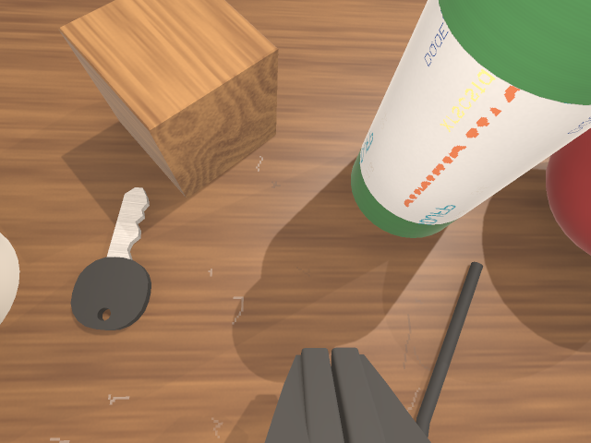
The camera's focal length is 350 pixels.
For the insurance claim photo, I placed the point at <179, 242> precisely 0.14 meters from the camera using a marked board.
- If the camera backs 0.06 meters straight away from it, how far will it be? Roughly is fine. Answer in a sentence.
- It works out to 0.2 meters.
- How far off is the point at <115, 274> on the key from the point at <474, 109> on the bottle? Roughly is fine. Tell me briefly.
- 0.13 meters
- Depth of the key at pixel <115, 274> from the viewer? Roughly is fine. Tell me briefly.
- 0.13 meters from the camera.
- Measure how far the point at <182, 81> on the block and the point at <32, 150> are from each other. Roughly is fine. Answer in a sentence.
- I get 0.09 meters.
